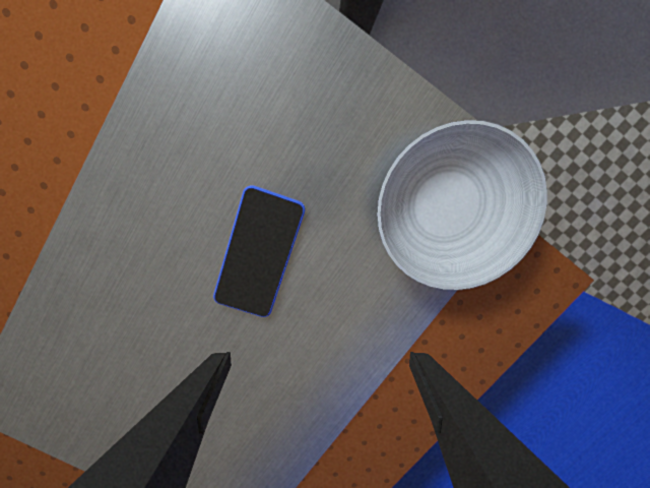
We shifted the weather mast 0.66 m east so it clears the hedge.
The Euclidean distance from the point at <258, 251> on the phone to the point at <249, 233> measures 0.02 m.
